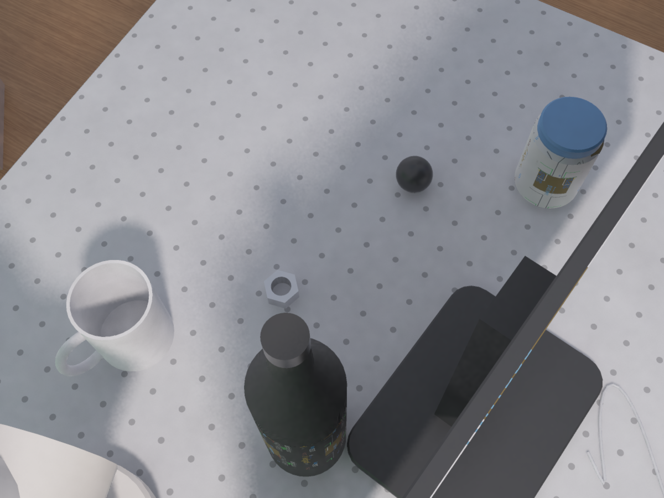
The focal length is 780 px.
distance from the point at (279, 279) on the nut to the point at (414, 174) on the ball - 7.1 in.
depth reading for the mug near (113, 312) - 31.2 in.
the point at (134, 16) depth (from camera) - 85.4 in.
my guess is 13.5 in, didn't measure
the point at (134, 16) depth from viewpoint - 85.4 in.
